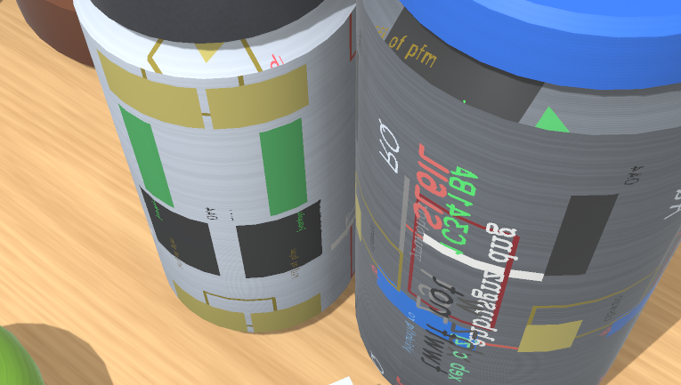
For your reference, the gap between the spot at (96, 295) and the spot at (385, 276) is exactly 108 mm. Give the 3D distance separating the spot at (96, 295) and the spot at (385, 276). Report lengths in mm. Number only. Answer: 108
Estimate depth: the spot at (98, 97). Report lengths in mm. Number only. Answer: 321
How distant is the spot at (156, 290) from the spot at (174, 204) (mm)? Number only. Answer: 70
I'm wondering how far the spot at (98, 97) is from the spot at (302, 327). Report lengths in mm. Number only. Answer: 118
